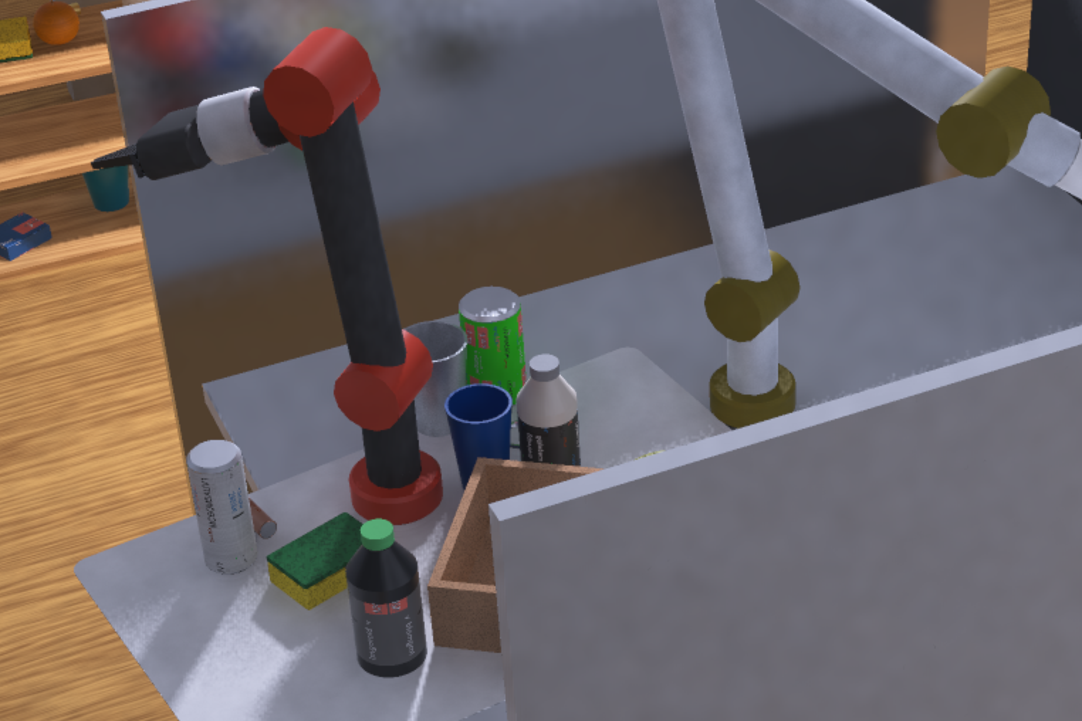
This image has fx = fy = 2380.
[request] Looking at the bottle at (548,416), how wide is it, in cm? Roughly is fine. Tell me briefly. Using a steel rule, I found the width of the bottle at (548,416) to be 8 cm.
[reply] 8 cm wide.
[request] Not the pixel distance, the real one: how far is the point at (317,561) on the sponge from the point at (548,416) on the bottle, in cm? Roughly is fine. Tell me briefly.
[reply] It comes to 36 cm.
